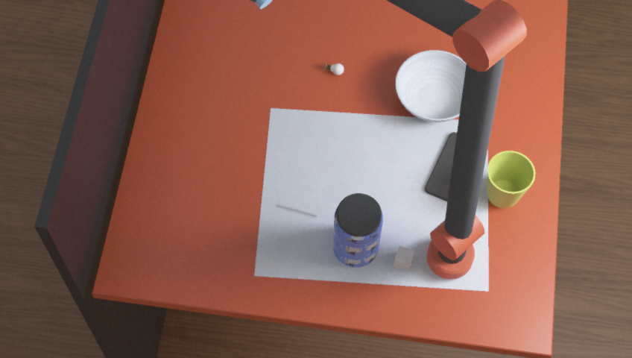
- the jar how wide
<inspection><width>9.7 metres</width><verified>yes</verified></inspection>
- It looks closer to 0.08 metres, so I'd double-check that 9.7 metres.
